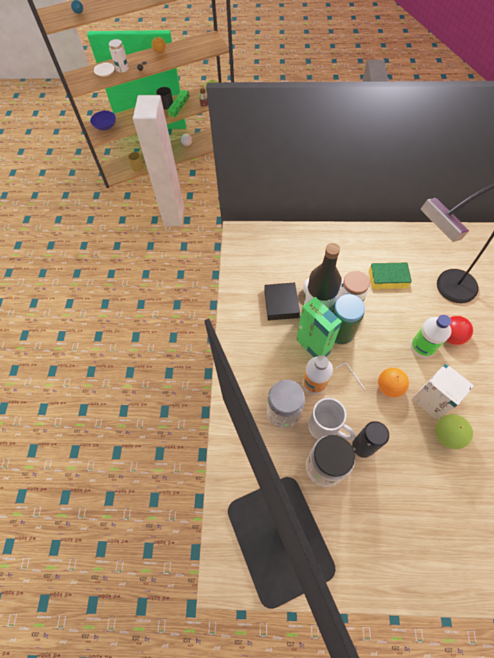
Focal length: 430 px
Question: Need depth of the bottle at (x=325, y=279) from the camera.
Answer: 96.2 centimeters

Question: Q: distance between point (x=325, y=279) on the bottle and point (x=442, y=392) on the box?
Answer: 35.5 centimeters

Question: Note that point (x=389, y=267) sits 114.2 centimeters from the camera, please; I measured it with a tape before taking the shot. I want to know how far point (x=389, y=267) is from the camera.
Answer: 114.2 centimeters

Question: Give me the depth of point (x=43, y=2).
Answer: 257.8 centimeters

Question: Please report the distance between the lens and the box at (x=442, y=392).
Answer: 89.4 centimeters

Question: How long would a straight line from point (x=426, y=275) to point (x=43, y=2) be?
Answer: 286.9 centimeters

